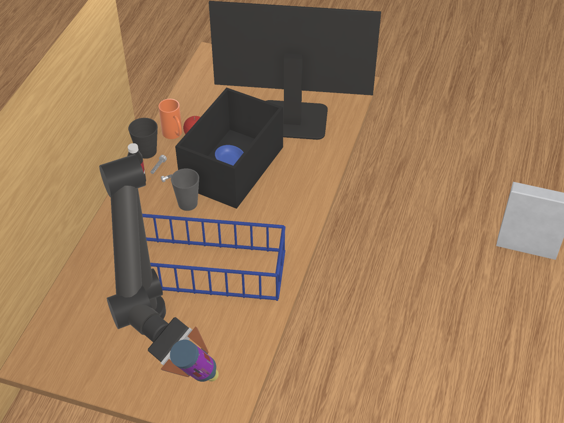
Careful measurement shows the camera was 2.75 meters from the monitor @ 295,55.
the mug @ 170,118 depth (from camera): 2.84 meters.
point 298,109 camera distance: 2.89 meters.
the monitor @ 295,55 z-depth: 2.75 meters.
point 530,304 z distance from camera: 3.48 meters.
